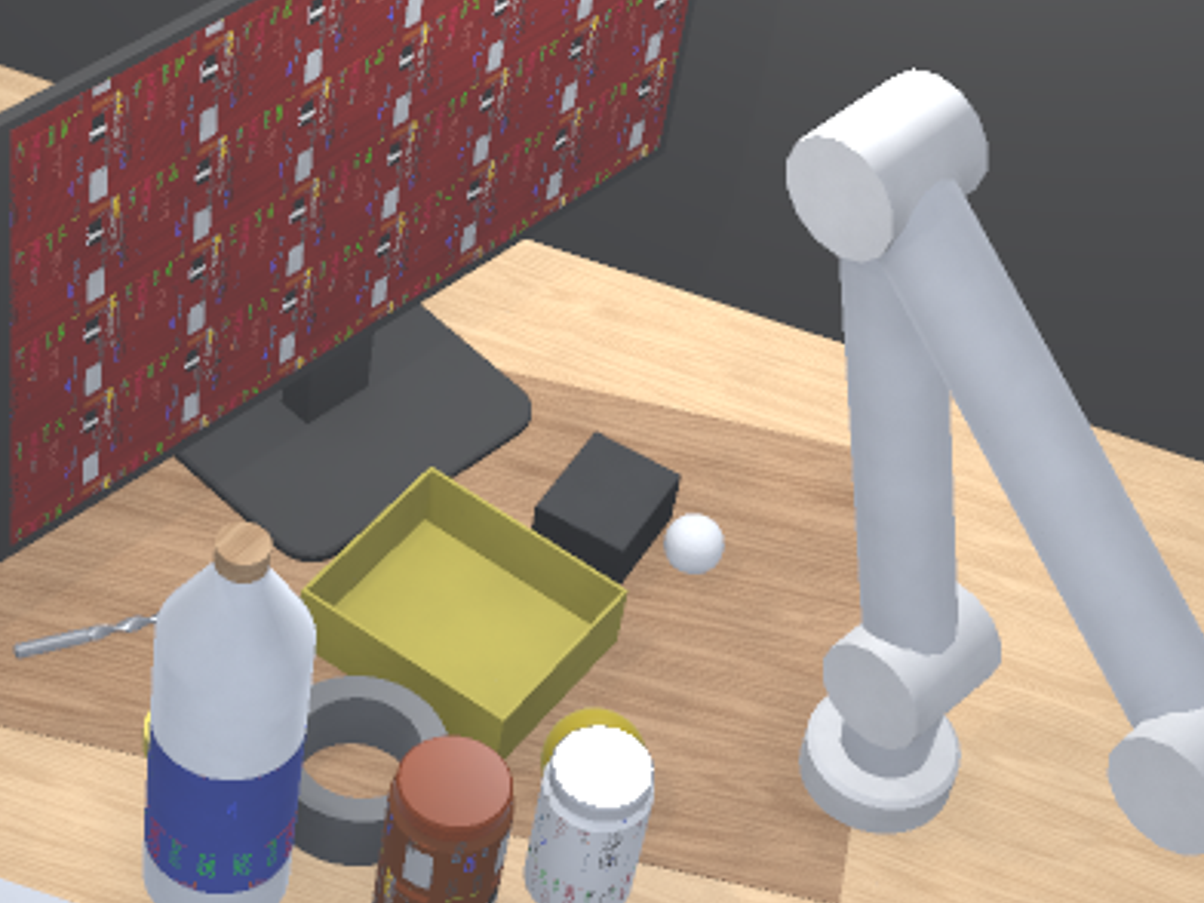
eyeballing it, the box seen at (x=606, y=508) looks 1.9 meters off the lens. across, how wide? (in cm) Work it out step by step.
Depth ~ 225.6 cm
Endpoints: (563, 475), (656, 534)
Span in pixels = sqrt((656 - 563)**2 + (534 - 475)**2) = 110 px
Focal length ~ 3450 px
Real span = depth * span in pixels / focal length = 225.6 * 110 / 3450 = 7.2 cm
